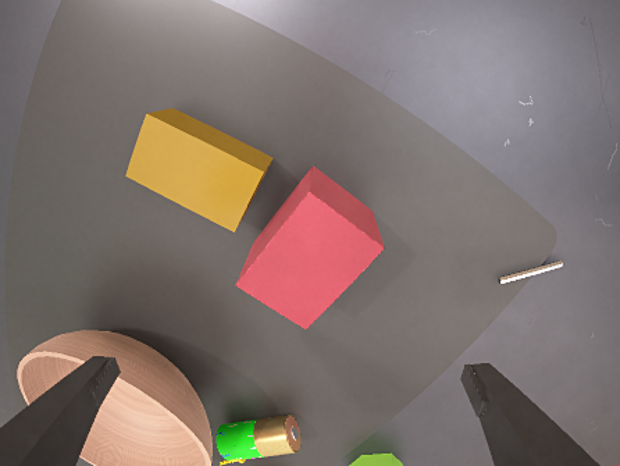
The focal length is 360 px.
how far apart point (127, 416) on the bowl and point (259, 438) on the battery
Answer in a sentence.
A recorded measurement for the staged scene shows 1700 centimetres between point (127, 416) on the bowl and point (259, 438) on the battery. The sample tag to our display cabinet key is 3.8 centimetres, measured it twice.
That 1700 centimetres doesn't fit this picture. I'd estimate 10.1 centimetres.
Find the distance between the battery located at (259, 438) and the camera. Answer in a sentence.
The depth is 19.3 centimetres.
